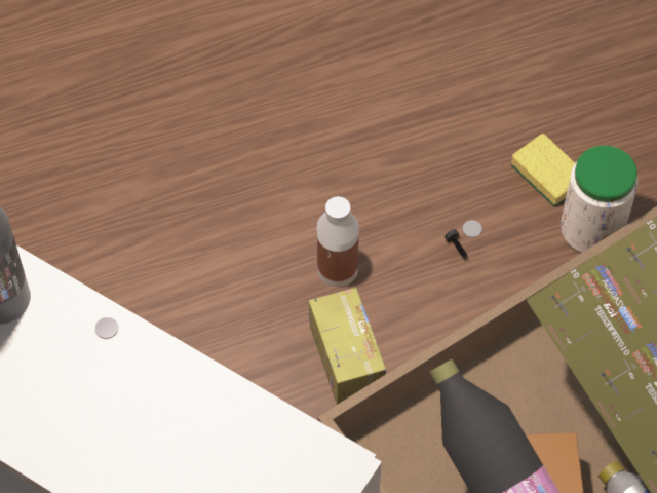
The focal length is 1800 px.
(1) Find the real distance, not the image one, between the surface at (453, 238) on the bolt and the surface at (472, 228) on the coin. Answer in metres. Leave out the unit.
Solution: 0.04
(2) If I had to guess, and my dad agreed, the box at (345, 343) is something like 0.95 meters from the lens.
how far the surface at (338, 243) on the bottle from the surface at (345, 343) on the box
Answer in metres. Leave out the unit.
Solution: 0.12
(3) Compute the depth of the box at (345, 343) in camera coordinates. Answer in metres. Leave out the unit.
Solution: 2.2
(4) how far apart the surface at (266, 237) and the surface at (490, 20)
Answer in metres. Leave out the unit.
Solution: 0.47
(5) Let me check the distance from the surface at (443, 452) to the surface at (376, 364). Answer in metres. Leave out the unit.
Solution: 0.14
